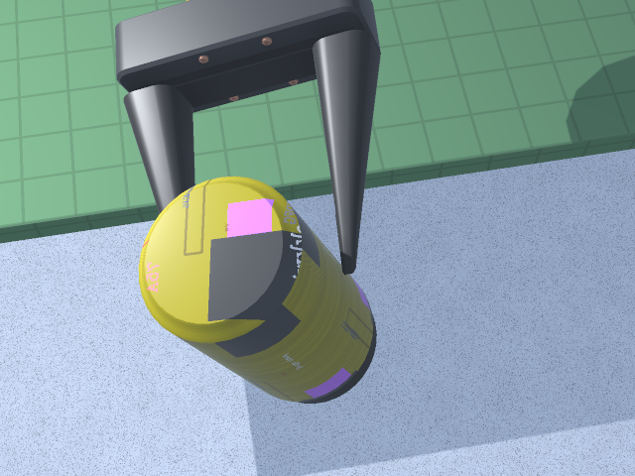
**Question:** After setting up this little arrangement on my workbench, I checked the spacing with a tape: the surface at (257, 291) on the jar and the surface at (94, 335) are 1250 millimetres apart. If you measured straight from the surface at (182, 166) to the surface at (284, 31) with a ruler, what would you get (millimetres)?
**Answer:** around 83 millimetres

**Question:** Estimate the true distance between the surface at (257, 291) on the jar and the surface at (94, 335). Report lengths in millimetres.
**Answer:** 1250 millimetres

